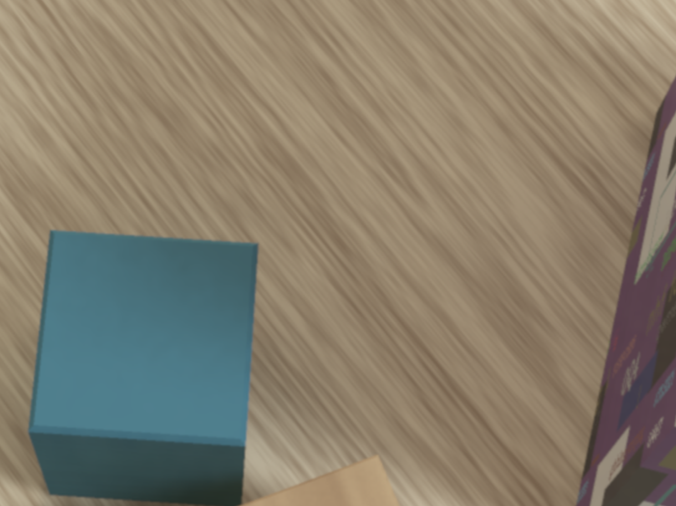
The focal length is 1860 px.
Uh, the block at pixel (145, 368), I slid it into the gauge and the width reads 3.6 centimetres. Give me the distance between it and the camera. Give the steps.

Physical size = 3.6 cm, as given
Endpoints: (36, 361), (250, 375)
Apparent size = √((250 − 36)² + (375 − 361)²) = 214 px
Distance from the camera = focal length × physical size ÷ apparent size = 1860 × 3.6 ÷ 214 = 31.3 cm
